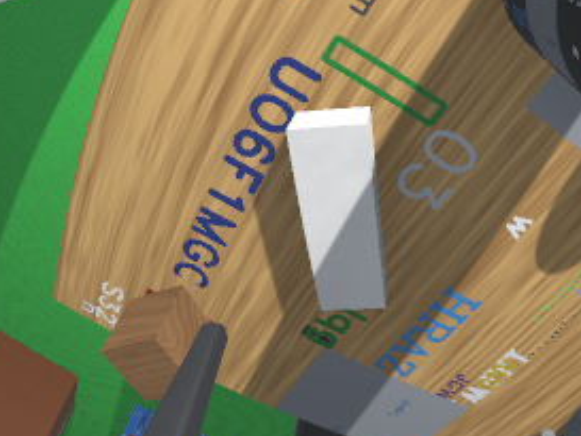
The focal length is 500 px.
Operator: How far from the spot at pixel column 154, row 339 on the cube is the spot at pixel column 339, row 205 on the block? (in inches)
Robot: I get 4.7 inches.
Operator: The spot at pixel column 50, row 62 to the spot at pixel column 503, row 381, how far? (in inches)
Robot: They're about 46.3 inches apart.
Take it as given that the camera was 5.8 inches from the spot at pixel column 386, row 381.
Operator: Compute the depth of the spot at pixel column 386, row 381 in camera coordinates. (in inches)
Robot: I'll go with the given 5.8 inches.
